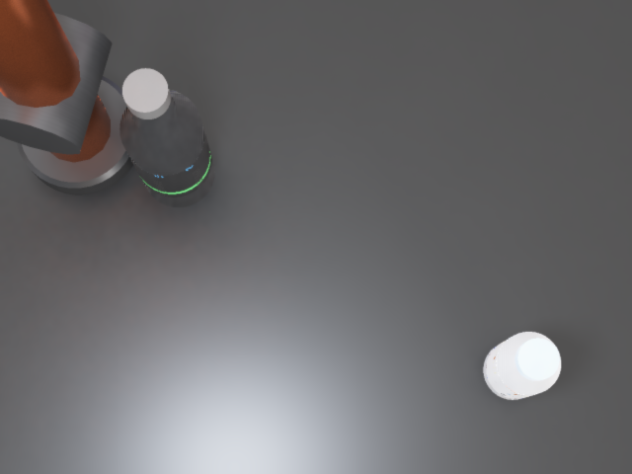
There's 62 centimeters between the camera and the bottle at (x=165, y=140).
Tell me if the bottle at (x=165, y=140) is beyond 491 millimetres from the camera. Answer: yep
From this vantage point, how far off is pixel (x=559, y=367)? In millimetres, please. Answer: 663 millimetres
